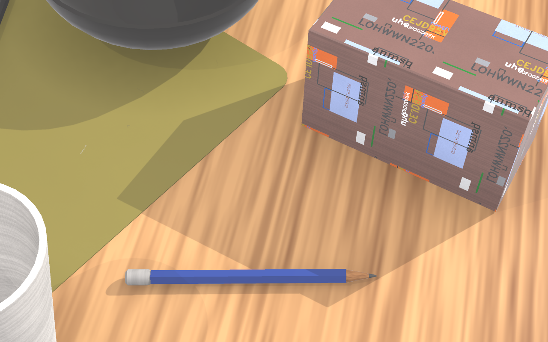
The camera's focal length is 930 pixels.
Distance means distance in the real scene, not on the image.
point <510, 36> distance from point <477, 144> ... 6cm.
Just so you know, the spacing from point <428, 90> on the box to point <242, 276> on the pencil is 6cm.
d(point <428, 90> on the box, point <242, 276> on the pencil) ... 6cm.
